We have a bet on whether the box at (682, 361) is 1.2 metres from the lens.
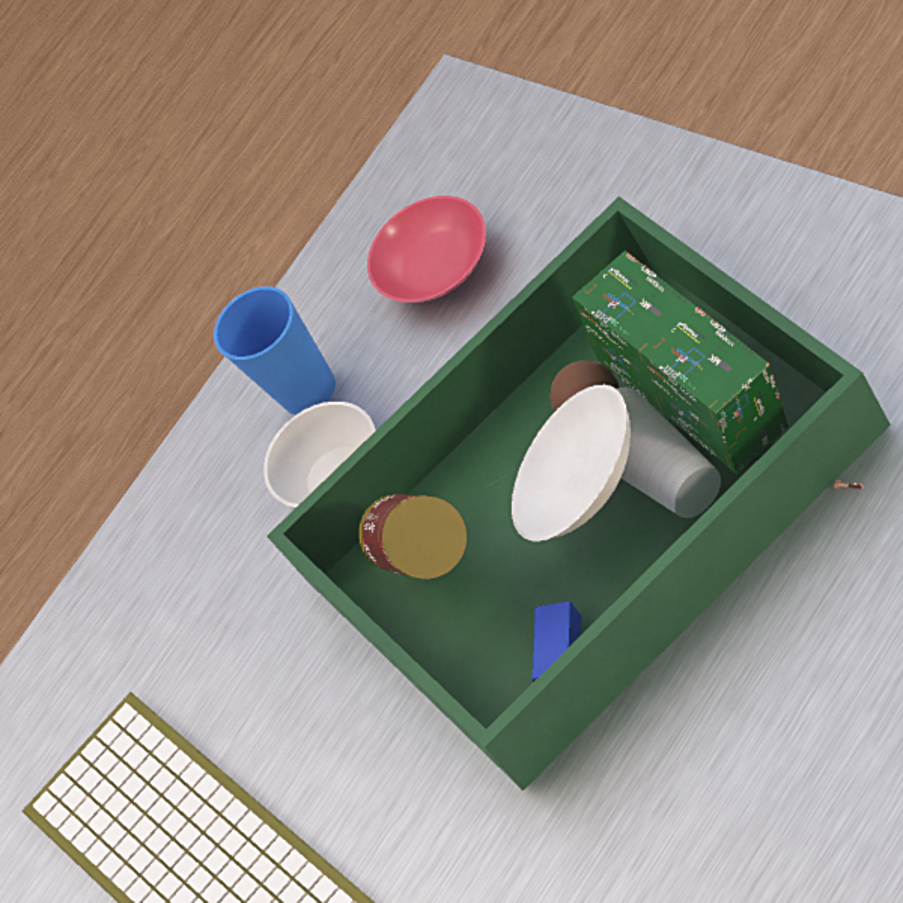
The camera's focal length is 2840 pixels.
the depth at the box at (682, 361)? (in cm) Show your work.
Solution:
Physical size ≈ 18.8 cm
Edges: (587, 283), (775, 437)
Size in the image = √((775 - 587)² + (437 - 283)²) = 243 px
Distance = focal length × physical size / size in the image = 2840 × 18.8 / 243 = 219.7 cm
